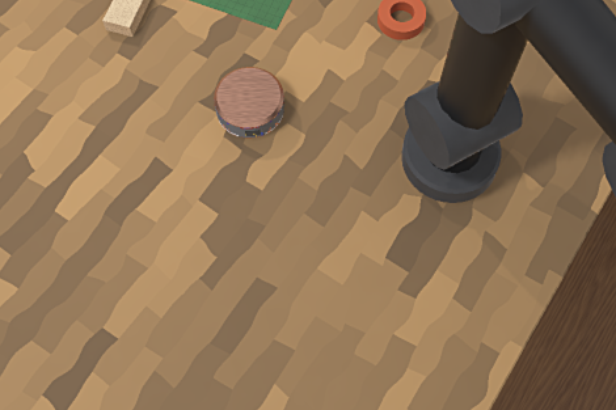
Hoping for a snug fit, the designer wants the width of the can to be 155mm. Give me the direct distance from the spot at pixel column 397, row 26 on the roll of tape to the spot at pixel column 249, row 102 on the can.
221mm.
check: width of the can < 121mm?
Yes.
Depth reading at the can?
1055mm.
